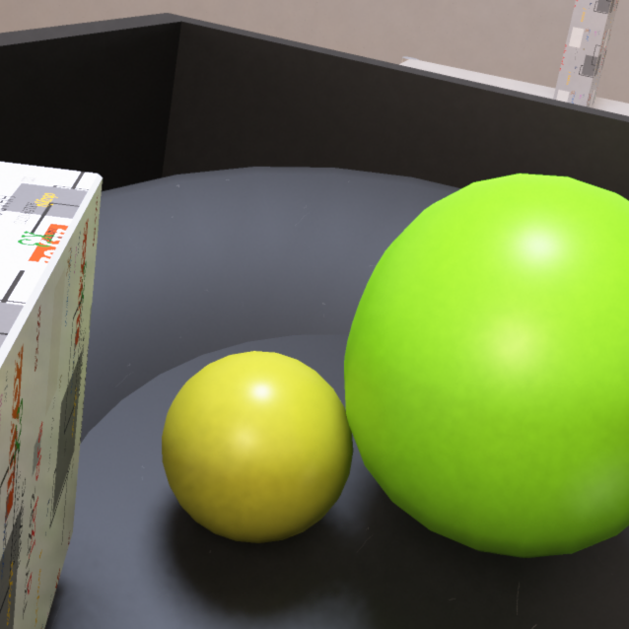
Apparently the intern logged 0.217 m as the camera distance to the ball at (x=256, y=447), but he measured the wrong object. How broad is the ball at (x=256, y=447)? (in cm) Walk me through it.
Depth ≈ 27.9 cm
Opposite edges: (166, 472), (347, 422)
Apparent span = sqrt((347 - 166)^2 + (472 - 422)^2) = 188 px
Focal length ≈ 1380 px
Real span = depth * apparent span / focal length = 27.9 * 188 / 1380 = 3.8 cm
